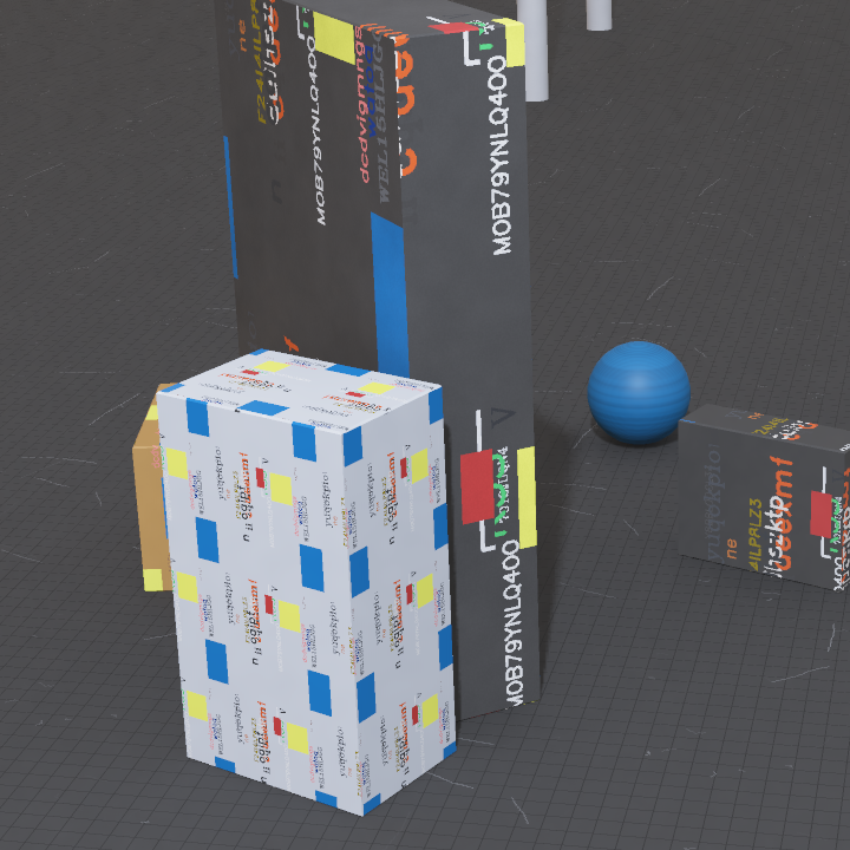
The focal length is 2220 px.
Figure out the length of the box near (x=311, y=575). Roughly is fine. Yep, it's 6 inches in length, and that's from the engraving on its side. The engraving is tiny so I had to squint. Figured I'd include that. Based on your figure, 6 inches.
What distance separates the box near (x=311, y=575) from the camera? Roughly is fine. It's 29 inches away.
